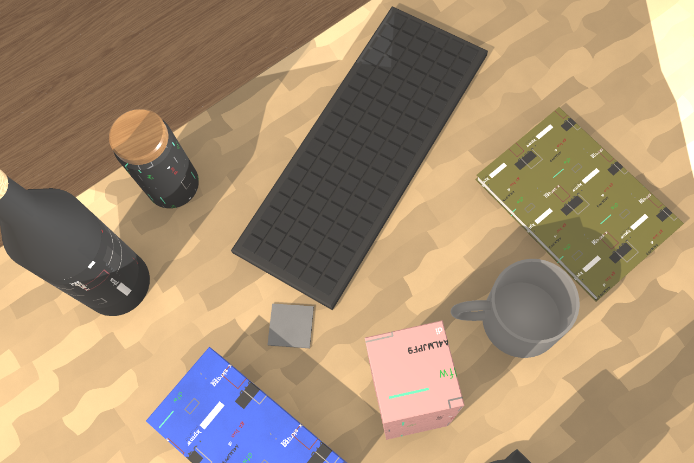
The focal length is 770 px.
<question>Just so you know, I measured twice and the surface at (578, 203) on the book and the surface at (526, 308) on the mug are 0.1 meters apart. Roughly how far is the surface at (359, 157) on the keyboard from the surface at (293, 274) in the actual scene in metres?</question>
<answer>It comes to 0.117 meters.</answer>
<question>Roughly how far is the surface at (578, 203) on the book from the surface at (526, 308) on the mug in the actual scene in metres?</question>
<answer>From what you told me, 0.1 meters.</answer>
